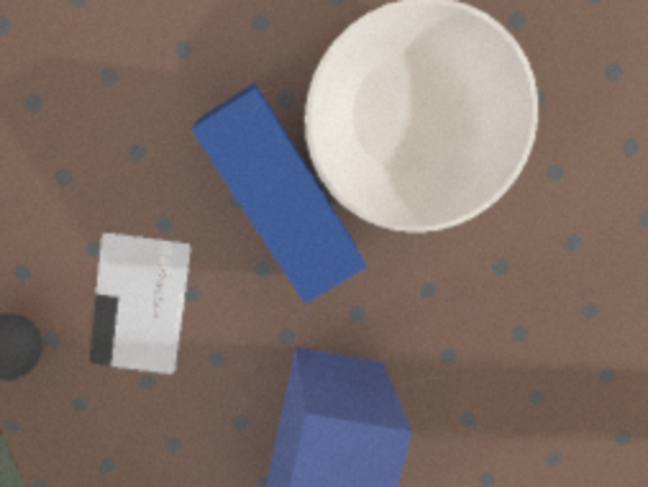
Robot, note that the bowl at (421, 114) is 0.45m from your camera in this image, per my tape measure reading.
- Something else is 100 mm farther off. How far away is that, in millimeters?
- 550 mm
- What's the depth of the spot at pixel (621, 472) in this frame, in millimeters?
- About 531 mm
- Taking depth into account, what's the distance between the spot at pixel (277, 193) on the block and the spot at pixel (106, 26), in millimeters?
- About 140 mm
